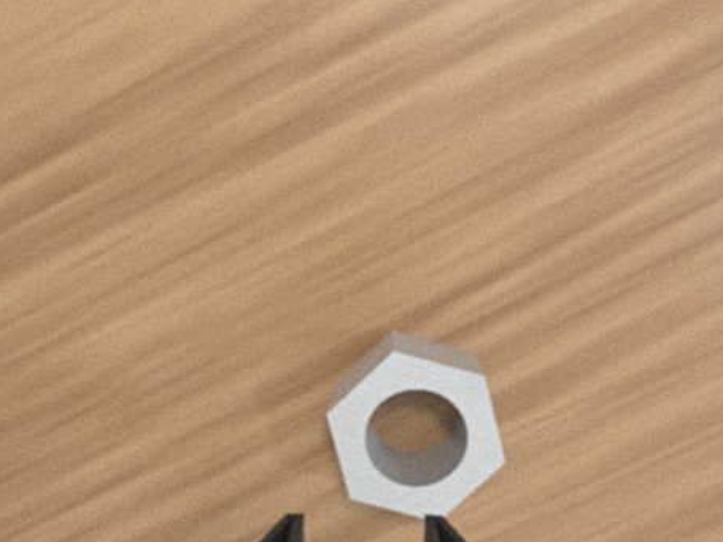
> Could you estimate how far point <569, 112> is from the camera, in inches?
It's roughly 7 inches from the lens.
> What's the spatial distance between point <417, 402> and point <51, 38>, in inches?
roughly 5 inches
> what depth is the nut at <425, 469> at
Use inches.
I'd estimate 7 inches.
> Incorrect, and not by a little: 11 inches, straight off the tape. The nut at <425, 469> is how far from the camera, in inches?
The depth is 11 inches.
